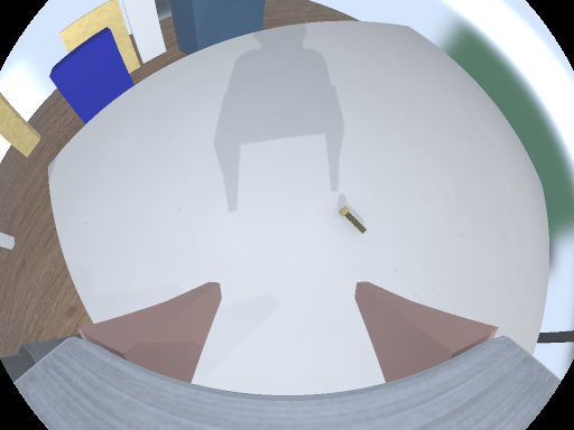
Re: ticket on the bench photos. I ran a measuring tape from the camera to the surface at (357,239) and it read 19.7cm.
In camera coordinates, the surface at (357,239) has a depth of 19.7cm.
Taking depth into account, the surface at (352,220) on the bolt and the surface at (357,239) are 2.1cm apart.
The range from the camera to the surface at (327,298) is 17.5cm.
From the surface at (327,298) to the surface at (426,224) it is 16.4cm.
